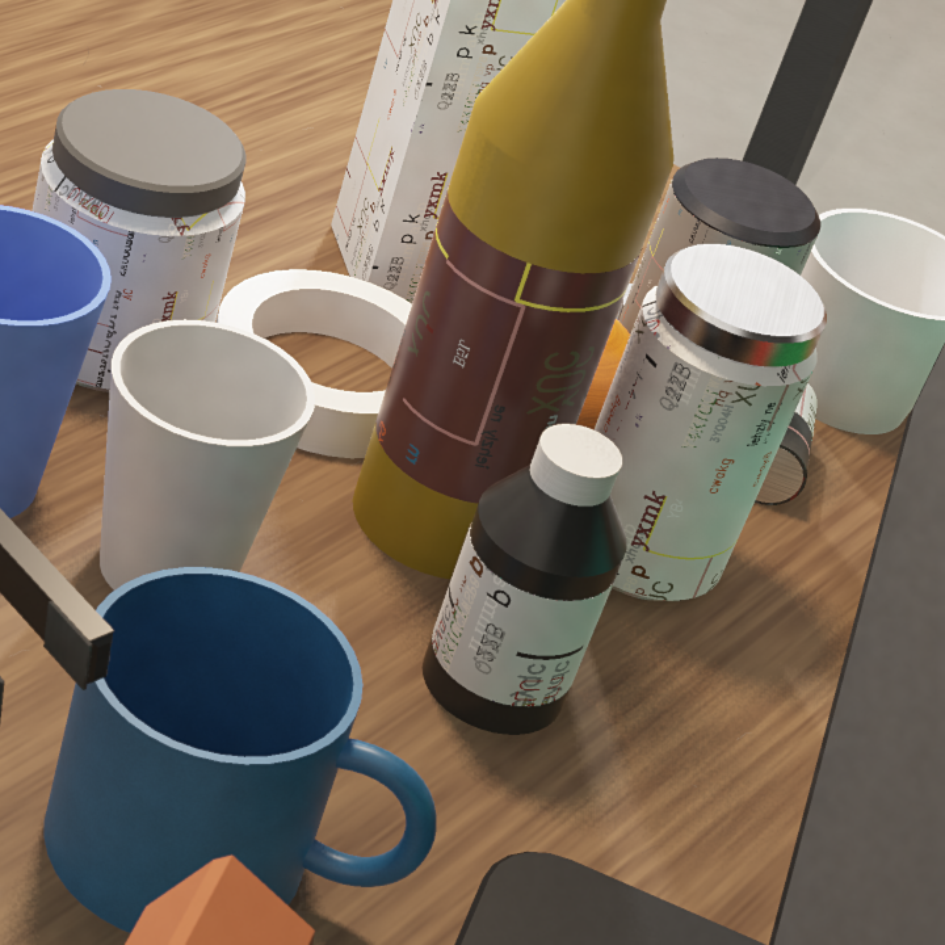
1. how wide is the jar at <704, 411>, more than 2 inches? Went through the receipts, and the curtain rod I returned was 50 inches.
yes
